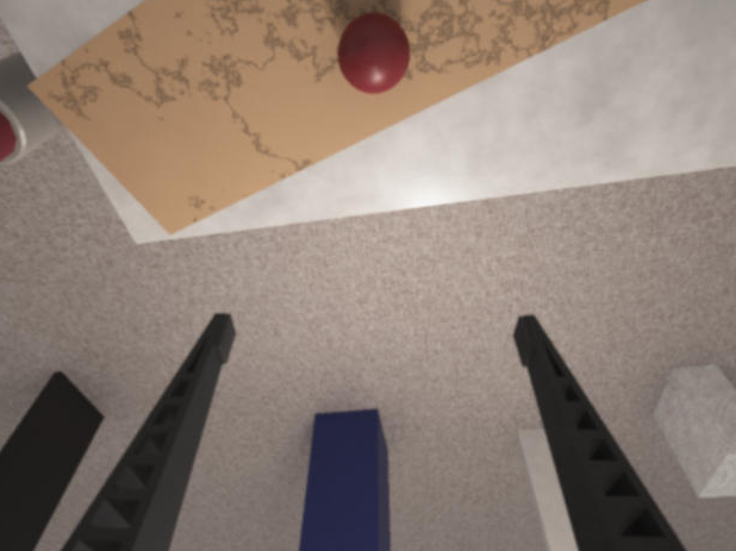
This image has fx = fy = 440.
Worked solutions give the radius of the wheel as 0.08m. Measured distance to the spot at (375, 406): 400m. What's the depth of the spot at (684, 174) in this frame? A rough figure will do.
1.43m
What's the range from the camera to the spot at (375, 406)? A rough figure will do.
I think there's been a mix-up: it looks like 2.26m, not 400m.
